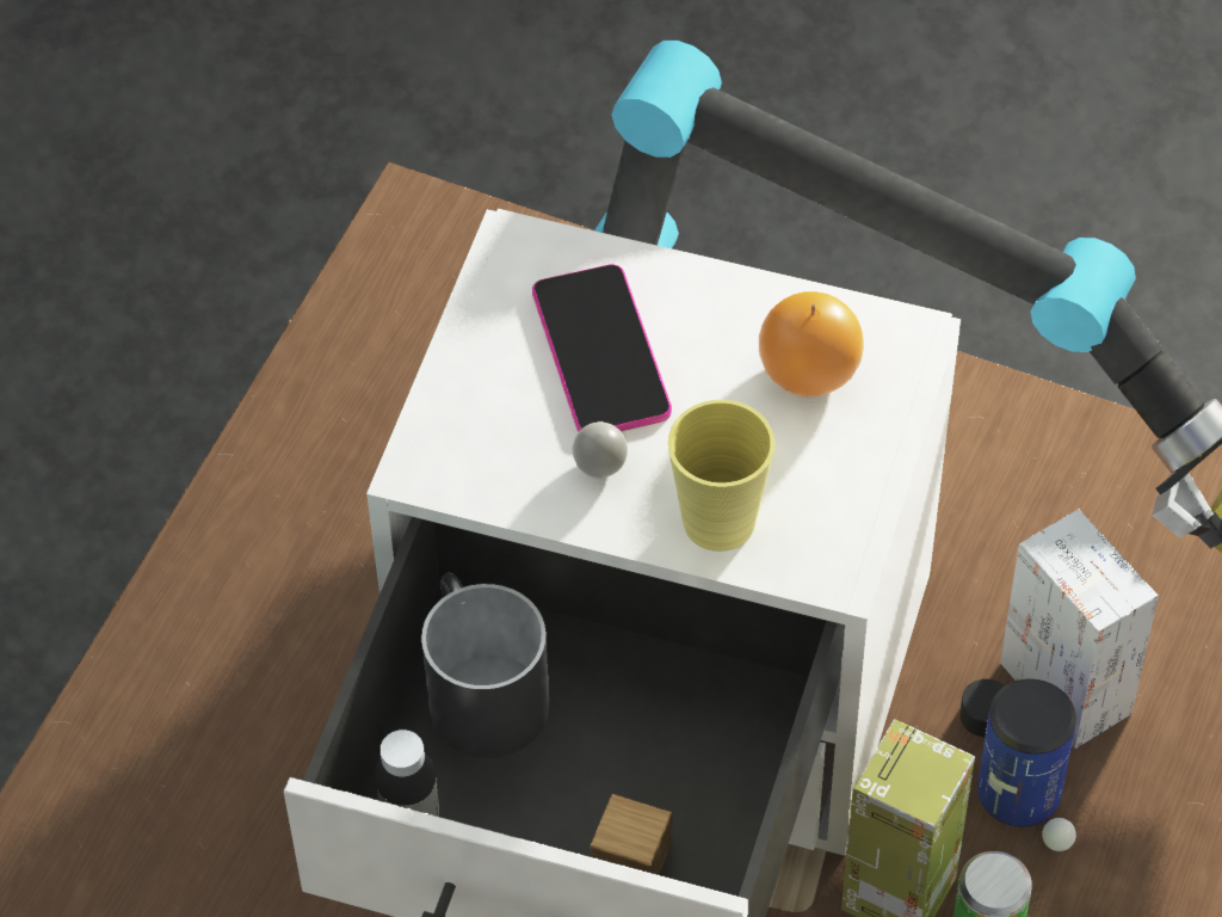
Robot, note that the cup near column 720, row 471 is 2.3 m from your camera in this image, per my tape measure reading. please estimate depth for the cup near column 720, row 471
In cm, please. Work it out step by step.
Distance from the camera = 230.0 cm (given)
Answer: 230.0 cm
